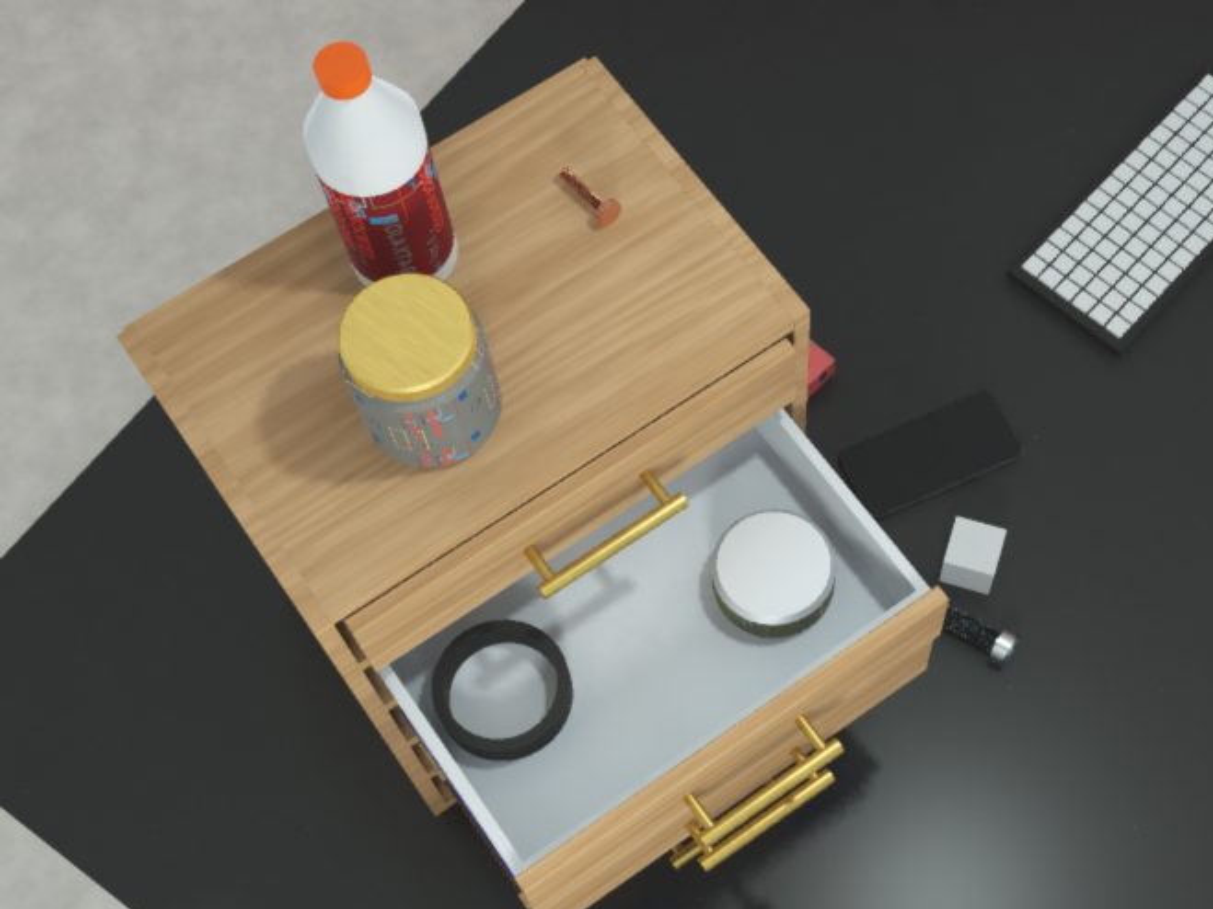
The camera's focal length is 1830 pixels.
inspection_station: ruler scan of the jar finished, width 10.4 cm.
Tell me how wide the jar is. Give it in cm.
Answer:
10.4 cm wide.
